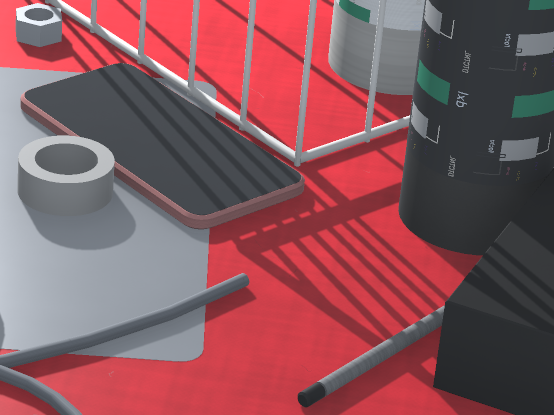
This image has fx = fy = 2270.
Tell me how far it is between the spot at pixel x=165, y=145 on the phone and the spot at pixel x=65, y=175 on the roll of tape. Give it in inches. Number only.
3

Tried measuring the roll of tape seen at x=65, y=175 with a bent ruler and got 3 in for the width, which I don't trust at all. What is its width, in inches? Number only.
1.9

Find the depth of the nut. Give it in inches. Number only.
50.4

